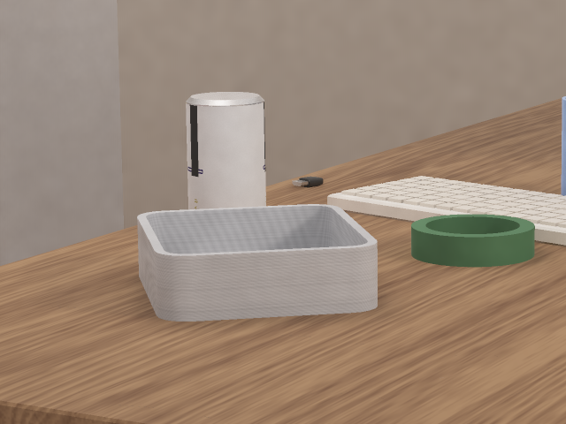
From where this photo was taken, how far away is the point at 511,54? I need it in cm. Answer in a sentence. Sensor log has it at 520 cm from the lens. The z-distance from the camera to the point at 511,54 is 520 centimetres.
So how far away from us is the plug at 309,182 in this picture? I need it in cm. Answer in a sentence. The camera is separated from the plug at 309,182 by 181 centimetres.
